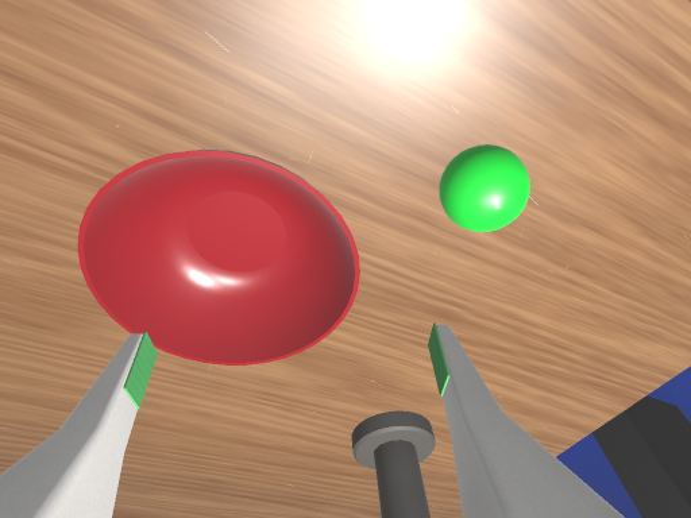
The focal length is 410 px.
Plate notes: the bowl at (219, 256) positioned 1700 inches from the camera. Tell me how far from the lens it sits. 1700 inches can't be right. It looks like about 11.3 inches.
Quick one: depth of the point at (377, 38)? Approximately 8.4 inches.
